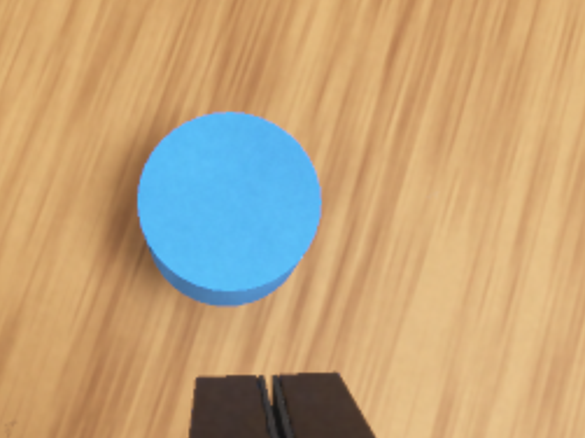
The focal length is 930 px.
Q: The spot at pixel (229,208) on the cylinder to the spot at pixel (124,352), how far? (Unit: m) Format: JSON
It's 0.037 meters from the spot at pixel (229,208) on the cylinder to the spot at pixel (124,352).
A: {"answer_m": 0.037}
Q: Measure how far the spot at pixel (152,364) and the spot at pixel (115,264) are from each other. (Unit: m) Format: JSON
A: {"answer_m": 0.02}
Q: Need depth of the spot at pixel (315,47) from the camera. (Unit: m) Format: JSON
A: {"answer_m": 0.183}
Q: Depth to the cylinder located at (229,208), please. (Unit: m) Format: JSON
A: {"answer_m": 0.151}
